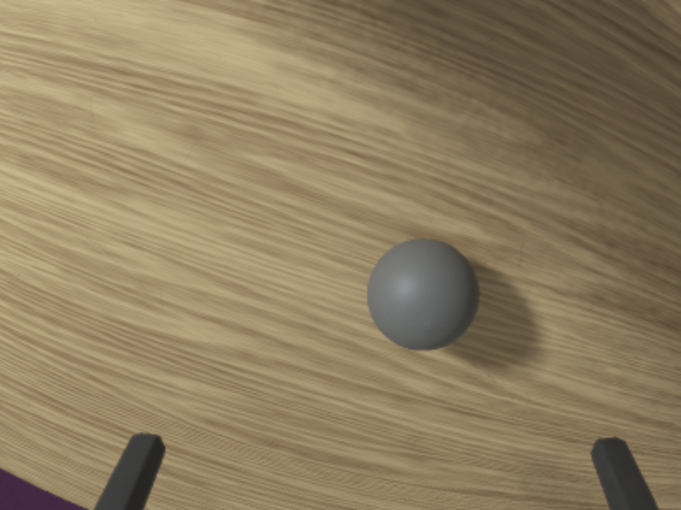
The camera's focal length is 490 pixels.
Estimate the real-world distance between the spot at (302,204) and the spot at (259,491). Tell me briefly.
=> Approximately 18 cm.
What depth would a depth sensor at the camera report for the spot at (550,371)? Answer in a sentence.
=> The camera is 20.6 cm from the spot at (550,371).
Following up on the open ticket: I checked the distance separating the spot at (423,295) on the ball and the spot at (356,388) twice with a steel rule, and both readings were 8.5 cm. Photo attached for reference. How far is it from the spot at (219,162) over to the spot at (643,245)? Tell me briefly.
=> Straight line: 17.2 cm.
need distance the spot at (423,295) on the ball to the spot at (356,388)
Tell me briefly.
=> 8.5 cm, as you mentioned.
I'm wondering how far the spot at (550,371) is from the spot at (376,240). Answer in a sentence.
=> It comes to 10.4 cm.
